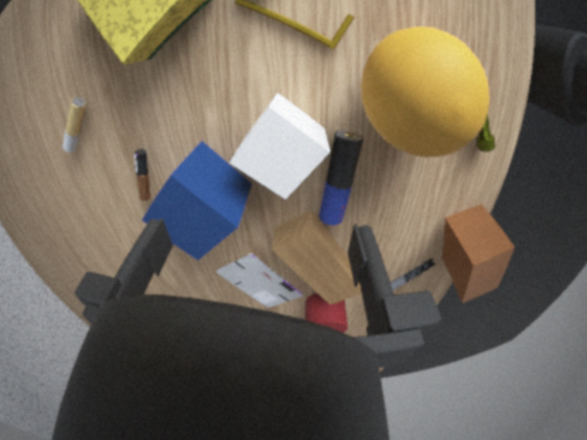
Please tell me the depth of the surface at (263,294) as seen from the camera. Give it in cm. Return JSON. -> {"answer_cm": 26.7}
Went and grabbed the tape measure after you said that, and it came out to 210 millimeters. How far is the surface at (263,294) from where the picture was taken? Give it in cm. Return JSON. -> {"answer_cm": 21}
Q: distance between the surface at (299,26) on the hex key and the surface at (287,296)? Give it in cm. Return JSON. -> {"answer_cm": 20}
